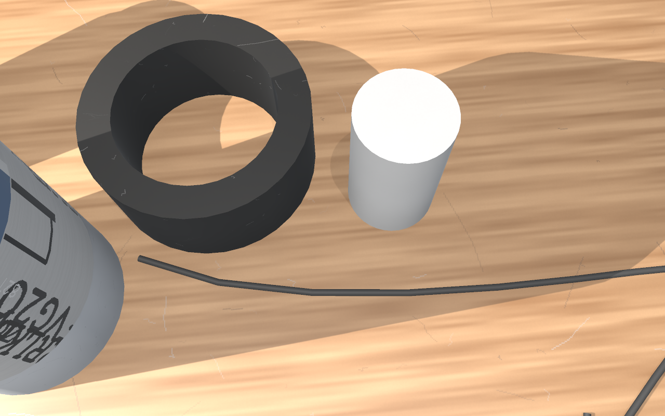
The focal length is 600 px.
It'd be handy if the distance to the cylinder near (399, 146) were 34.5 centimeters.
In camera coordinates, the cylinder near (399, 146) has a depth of 23.4 centimeters.
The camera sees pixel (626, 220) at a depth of 30.4 centimeters.
